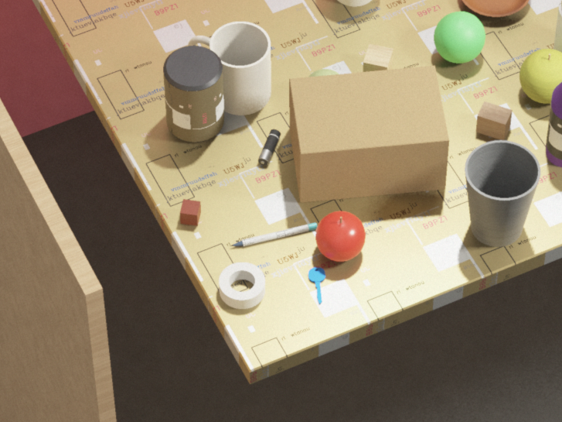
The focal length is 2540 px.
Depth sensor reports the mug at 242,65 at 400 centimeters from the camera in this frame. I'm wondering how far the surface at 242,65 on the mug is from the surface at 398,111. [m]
Straight line: 0.32 m.

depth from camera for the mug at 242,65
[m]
The depth is 4 m.

